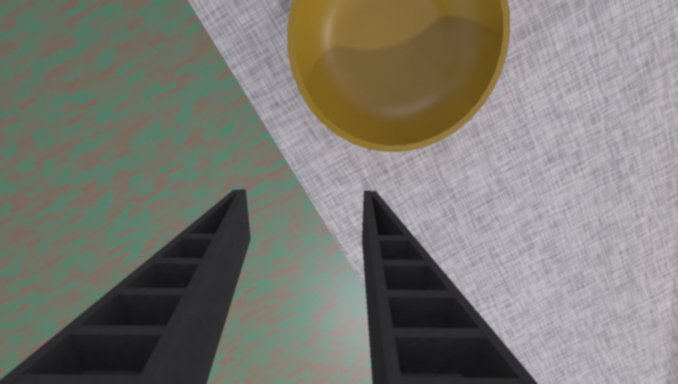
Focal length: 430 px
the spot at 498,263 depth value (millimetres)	248
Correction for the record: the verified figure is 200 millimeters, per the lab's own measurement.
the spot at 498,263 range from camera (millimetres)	200
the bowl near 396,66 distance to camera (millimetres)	161
